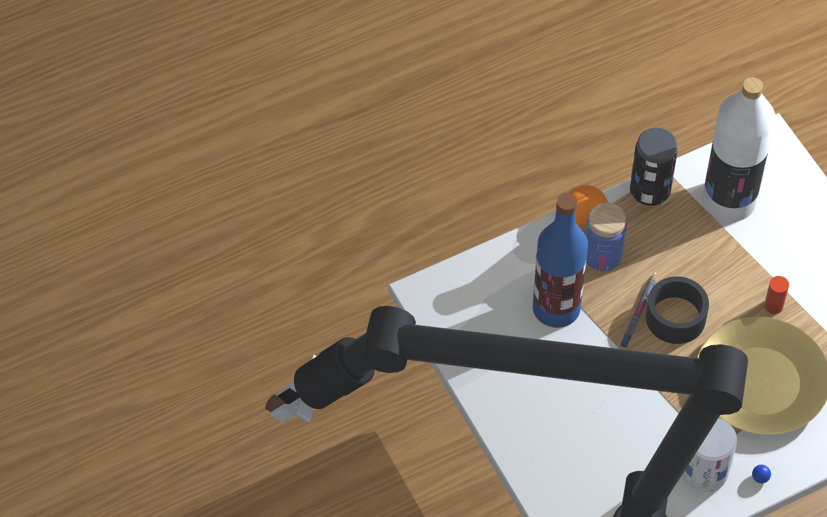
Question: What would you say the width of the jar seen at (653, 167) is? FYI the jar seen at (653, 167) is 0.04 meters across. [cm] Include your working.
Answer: Actual size = 4.0 cm, as given
So the width is 4.0 cm.
